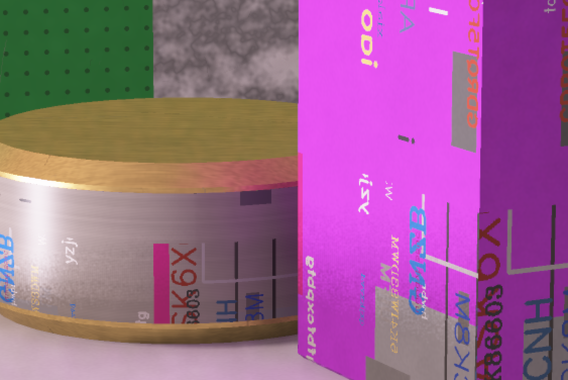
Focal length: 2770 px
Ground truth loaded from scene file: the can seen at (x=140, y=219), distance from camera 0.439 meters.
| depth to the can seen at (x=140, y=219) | 0.439 meters. |
